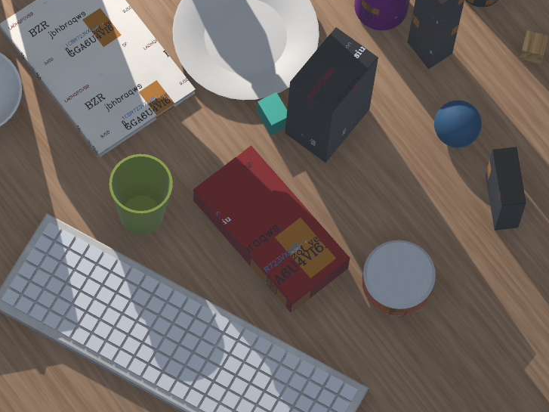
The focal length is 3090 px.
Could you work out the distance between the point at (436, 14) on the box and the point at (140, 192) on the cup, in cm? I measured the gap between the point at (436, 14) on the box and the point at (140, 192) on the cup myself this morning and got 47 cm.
47
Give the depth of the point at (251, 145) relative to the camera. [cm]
420
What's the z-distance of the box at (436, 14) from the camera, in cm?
413
